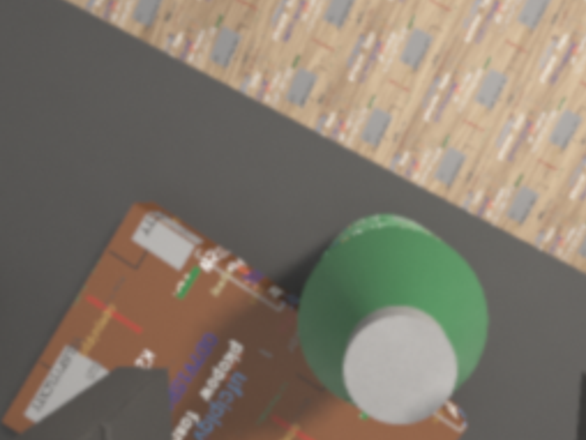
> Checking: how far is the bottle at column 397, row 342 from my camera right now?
Close to 0.147 meters.
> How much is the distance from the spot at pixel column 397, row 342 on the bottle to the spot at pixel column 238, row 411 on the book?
Around 0.19 meters.
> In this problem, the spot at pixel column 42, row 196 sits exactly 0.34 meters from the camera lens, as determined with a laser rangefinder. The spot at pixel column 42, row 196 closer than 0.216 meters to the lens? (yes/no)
No.
